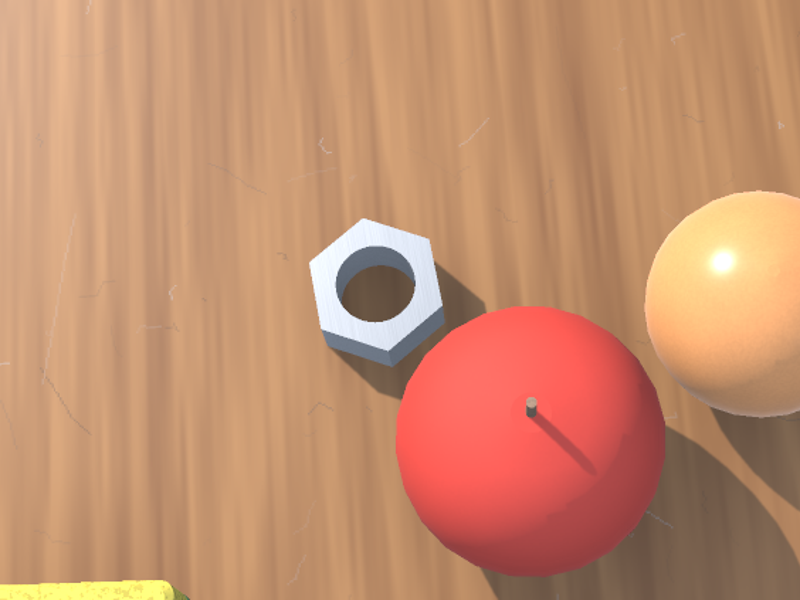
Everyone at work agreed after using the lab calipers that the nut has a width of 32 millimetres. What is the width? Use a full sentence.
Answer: The true width of the nut is 32 millimetres.
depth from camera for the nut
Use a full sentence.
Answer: Measured from the camera, the nut is 481 millimetres away.
